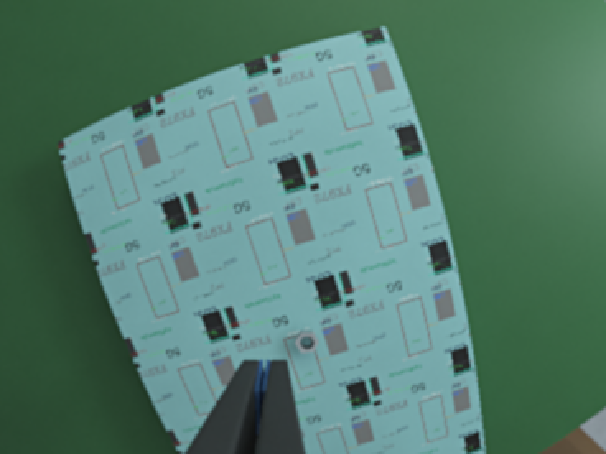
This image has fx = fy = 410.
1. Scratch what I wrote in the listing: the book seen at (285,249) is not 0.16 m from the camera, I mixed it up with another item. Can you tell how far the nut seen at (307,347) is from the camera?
Approx. 0.185 m
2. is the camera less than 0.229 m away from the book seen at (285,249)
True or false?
True
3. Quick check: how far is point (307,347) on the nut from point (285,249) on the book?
Approx. 0.047 m
